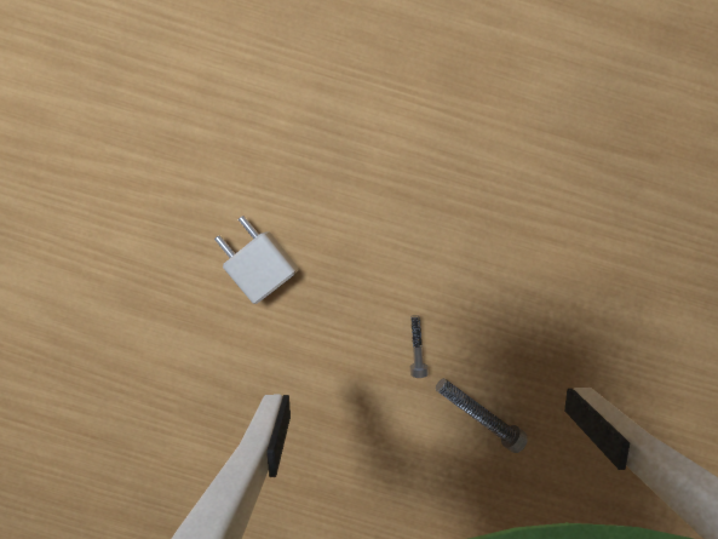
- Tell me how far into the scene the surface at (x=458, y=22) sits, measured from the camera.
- 8.4 inches
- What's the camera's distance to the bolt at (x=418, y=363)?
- 9.4 inches
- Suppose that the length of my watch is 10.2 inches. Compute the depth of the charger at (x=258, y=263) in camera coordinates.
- 8.7 inches
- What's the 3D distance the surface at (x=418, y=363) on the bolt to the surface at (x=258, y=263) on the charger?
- 4.5 inches
